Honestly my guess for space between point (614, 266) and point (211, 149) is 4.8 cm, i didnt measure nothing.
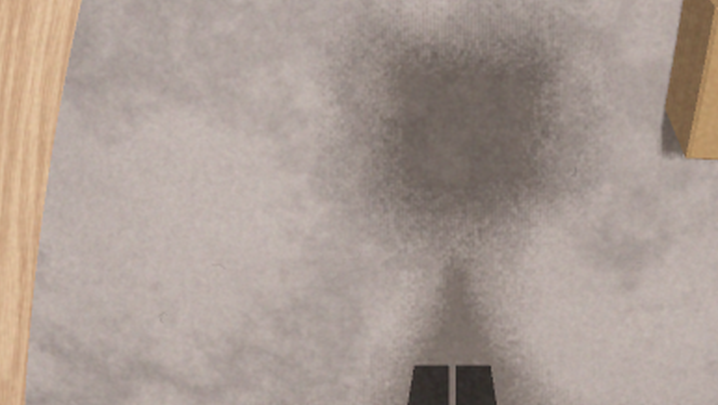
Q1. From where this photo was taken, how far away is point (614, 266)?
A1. Approximately 21.8 cm.

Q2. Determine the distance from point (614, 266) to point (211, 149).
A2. Approximately 11.4 cm.

